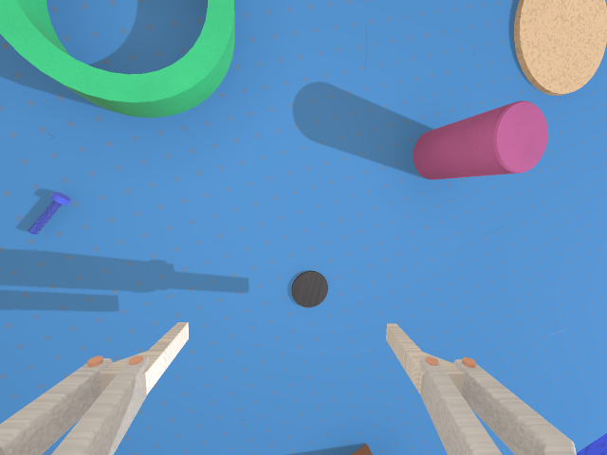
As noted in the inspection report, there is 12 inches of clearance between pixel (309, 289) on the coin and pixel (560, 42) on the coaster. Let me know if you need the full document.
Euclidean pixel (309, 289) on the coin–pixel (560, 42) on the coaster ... 12 inches
